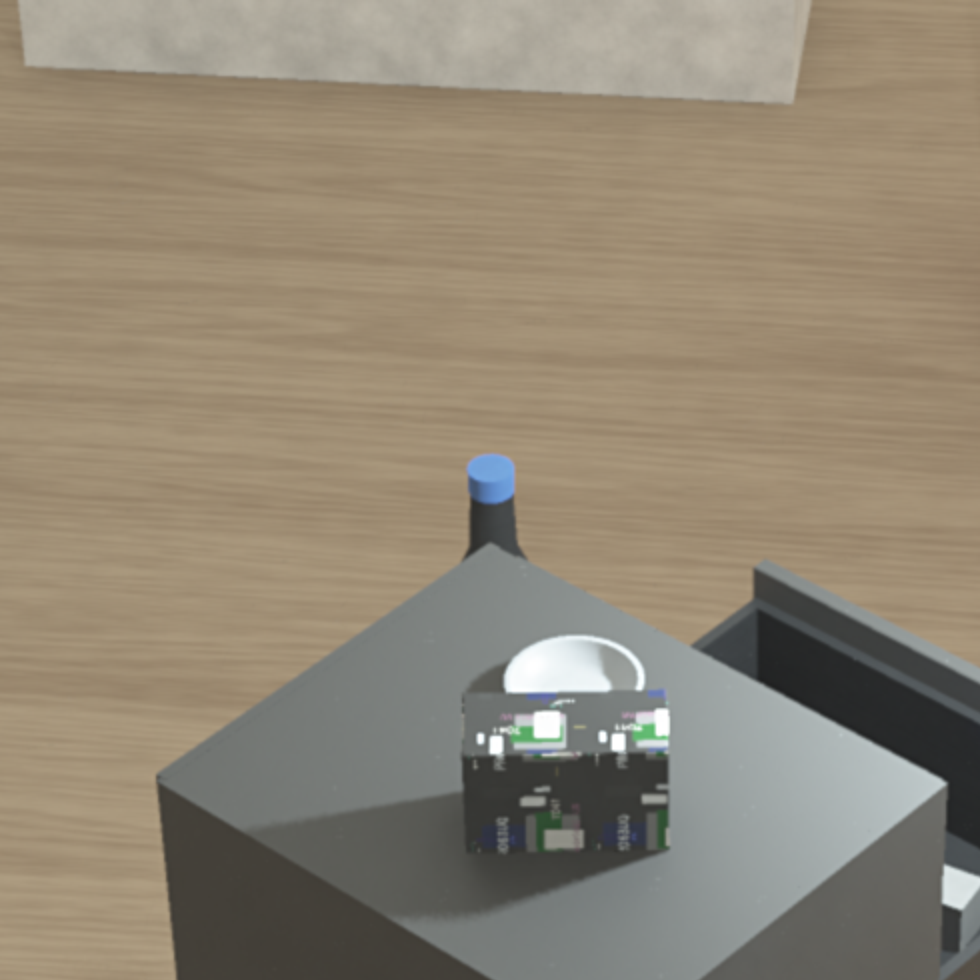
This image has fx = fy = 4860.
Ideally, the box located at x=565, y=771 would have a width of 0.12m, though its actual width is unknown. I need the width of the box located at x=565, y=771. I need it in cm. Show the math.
Distance ≈ 263.3 cm
Edges: (462, 773), (666, 769)
Size in the image = √((666 − 462)² + (773 − 769)²) = 204 px
Real size = distance × size in the image / focal length = 263.3 × 204 / 4860 = 11.1 cm
